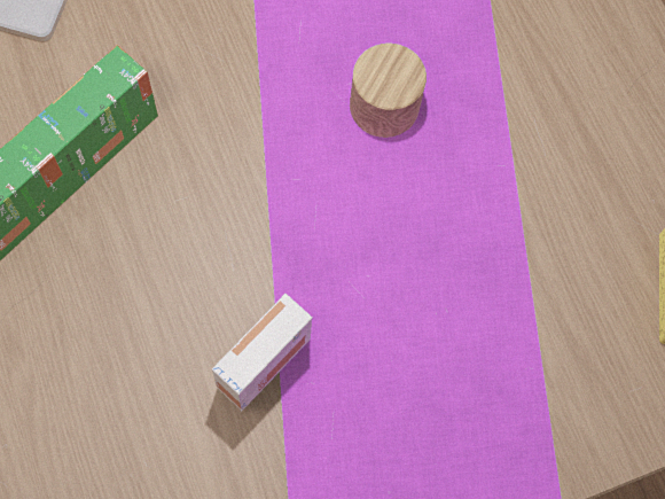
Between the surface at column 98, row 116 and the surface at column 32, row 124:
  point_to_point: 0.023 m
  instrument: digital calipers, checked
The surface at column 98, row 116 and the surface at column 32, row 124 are 0.023 m apart.
